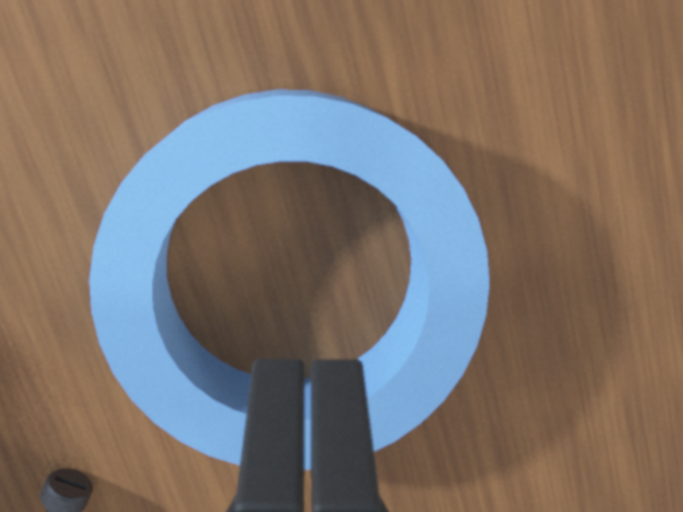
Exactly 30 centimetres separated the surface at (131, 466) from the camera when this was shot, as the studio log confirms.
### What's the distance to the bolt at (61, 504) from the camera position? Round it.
28 centimetres.

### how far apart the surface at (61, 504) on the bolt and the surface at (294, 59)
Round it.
Straight line: 21 centimetres.

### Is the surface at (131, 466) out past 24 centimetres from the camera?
Yes

